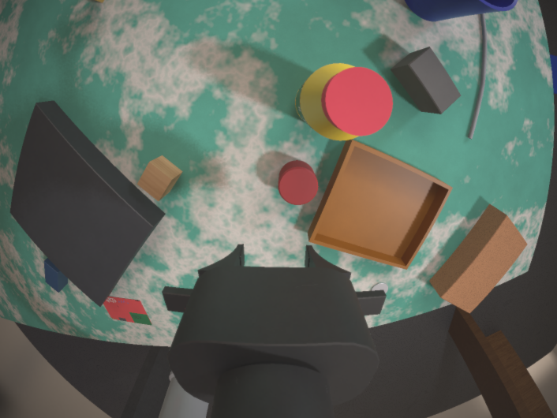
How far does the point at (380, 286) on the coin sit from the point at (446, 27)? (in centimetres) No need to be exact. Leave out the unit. 31
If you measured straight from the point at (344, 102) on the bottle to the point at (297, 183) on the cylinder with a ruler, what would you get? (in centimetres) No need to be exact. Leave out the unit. 12
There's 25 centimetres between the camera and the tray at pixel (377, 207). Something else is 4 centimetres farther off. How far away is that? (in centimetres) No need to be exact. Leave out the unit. 29
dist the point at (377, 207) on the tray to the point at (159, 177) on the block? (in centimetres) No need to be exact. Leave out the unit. 22
